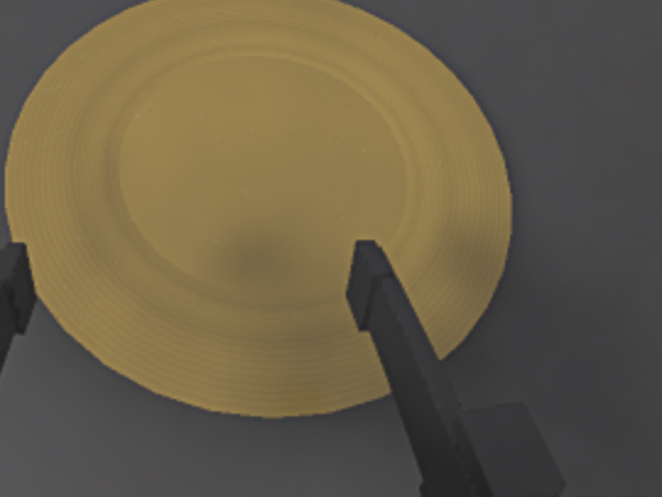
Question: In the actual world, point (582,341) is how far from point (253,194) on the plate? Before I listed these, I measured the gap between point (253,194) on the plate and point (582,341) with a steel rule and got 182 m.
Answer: That 182 m doesn't fit this picture. I'd estimate 182 mm.

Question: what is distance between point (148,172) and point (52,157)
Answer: Roughly 46 mm

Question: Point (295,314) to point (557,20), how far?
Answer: Roughly 328 mm

